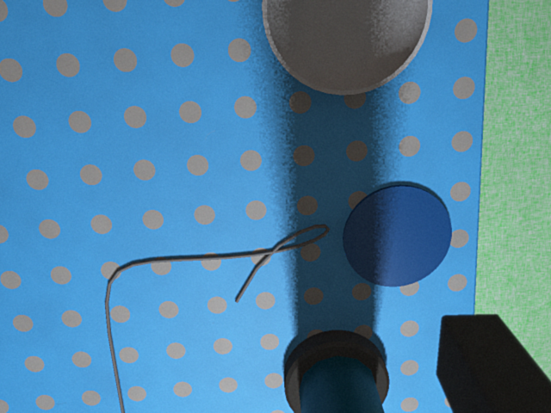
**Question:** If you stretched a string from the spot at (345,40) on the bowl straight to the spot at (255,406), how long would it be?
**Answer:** About 32.1 cm.

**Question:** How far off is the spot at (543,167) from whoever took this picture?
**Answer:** About 105.4 cm.

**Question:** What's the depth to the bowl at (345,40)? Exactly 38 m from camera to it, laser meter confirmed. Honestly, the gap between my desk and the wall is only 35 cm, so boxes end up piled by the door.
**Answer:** 38 m can't be right. It looks like about 37.7 cm.

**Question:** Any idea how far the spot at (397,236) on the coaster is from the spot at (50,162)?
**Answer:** About 27.1 cm.

